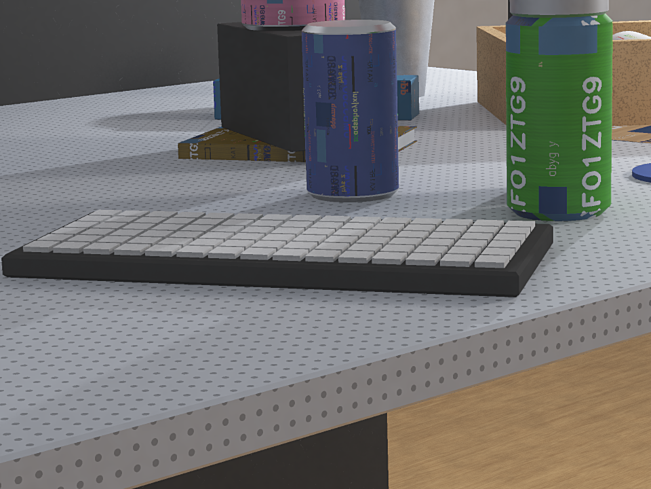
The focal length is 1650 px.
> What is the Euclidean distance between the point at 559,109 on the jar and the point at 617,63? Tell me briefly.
Just about 42.8 centimeters.
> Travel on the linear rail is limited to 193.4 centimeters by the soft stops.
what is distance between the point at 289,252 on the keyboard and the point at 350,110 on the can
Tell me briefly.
Roughly 23.6 centimeters.
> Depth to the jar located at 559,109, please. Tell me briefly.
104.5 centimeters, roughly.
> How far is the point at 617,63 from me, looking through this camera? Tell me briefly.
Its depth is about 145.2 centimeters.
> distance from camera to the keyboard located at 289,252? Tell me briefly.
Roughly 92.1 centimeters.
